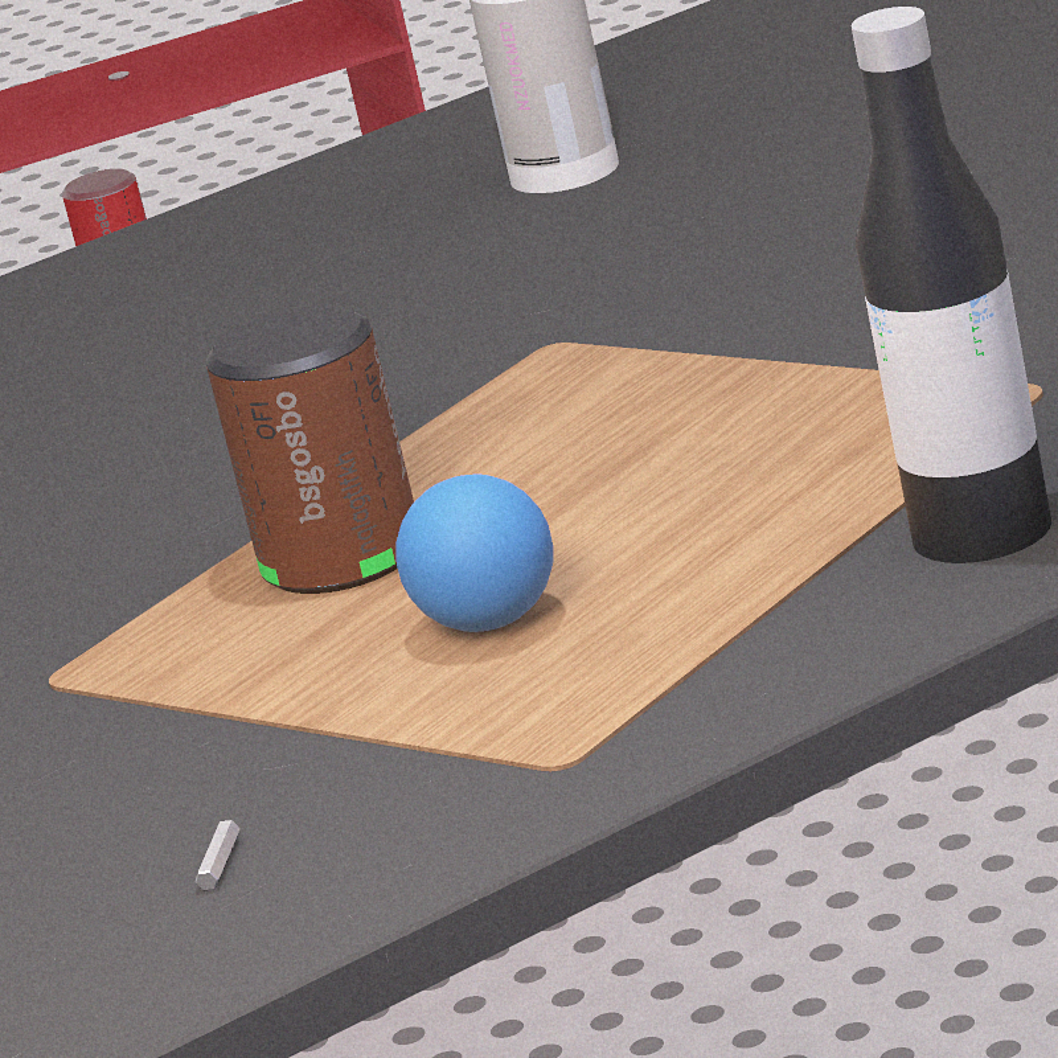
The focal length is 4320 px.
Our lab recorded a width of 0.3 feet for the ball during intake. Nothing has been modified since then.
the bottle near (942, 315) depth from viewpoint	8.1 feet
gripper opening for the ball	0.3 feet
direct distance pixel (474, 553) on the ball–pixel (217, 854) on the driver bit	0.9 feet
